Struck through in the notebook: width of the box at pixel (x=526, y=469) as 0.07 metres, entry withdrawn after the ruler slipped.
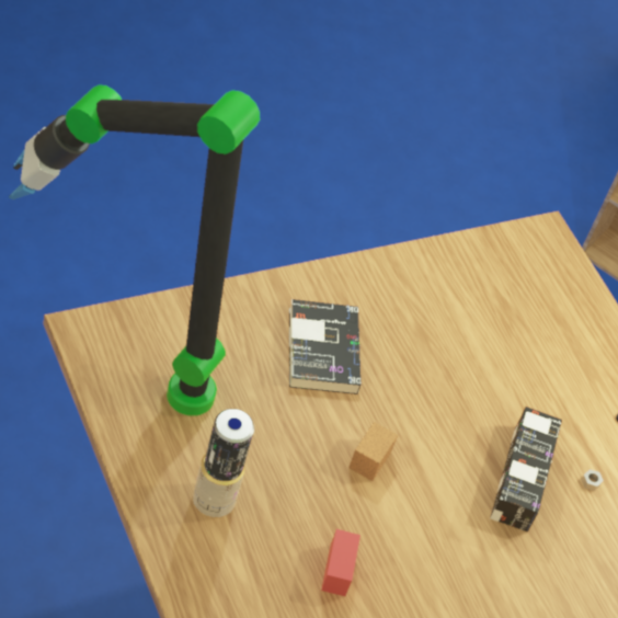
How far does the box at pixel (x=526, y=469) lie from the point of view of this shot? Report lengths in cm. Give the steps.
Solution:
Physical span: about 7.8 cm
Edges: (505, 463), (547, 475)
Span in the image = sqrt((547 - 505)^2 + (475 - 463)^2) = 44 px
Focal length: about 1640 px
Depth = focal length * physical span / span in the image = 1640 * 7.8 / 44 = 290.7 cm
